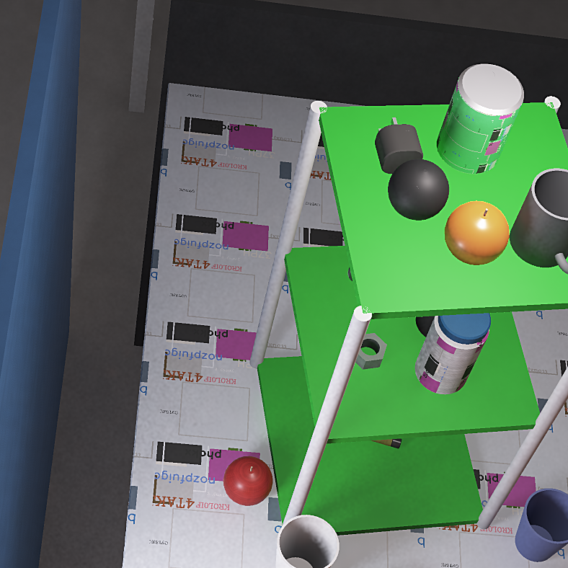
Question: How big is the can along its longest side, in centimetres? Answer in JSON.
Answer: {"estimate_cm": 13}

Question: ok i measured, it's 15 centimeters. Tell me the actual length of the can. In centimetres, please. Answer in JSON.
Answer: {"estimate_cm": 15}

